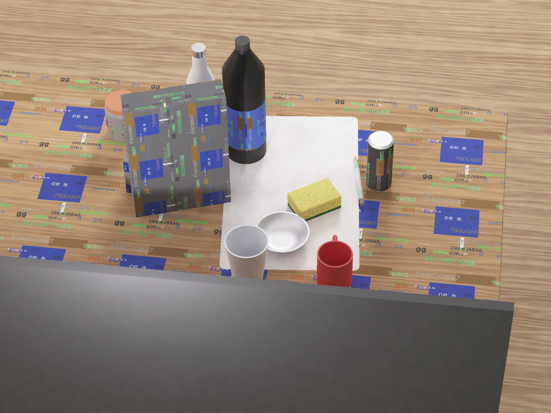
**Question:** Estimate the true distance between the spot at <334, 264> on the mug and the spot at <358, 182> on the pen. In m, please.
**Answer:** 0.23 m

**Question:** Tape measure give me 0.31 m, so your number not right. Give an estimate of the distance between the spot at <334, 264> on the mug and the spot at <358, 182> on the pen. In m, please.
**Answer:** 0.31 m

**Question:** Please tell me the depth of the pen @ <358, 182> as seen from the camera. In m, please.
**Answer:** 4.45 m

